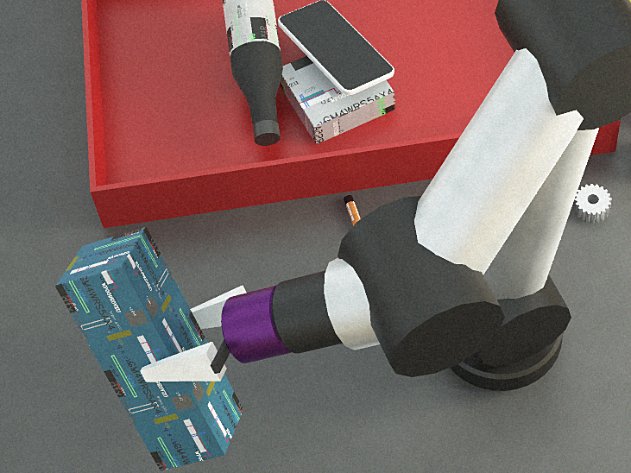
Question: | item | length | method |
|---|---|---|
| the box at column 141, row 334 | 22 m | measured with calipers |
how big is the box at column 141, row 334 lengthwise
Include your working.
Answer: 22 m can't be right, so I'll go by the picture.
Depth ≈ 132.3 cm
Endpoints: (93, 243), (208, 458)
Span in pixels = sqrt((208 - 93)^2 + (458 - 243)^2) = 244 px
Focal length ≈ 1490 px
Real span = depth * span in pixels / focal length = 132.3 * 244 / 1490 = 21.7 cm
